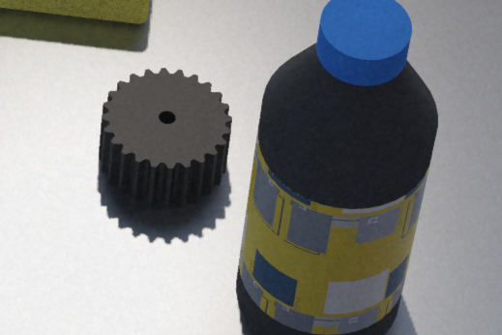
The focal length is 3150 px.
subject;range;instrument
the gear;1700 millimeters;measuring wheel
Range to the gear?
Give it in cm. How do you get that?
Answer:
Distance = 170.0 cm (from the question)
So the depth is 170.0 cm.
